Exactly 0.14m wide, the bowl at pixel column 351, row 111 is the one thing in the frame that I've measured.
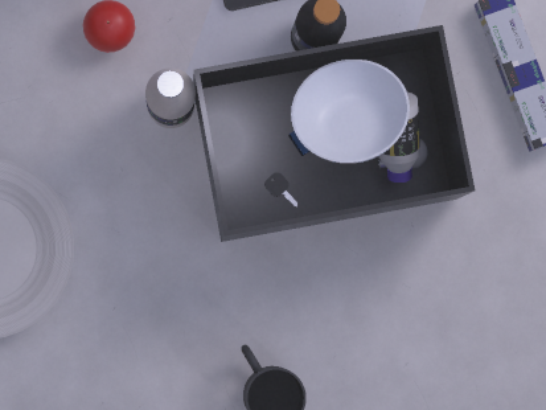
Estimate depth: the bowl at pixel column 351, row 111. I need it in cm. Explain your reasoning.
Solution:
True size ≈ 14.0 cm (given)
Opposite edges: (291, 111), (409, 111)
Size in the image = 409 − 291 = 118 px
Focal length ≈ 2120 px
Depth = focal length × true size / size in the image = 2120 × 14.0 / 118 = 251.5 cm
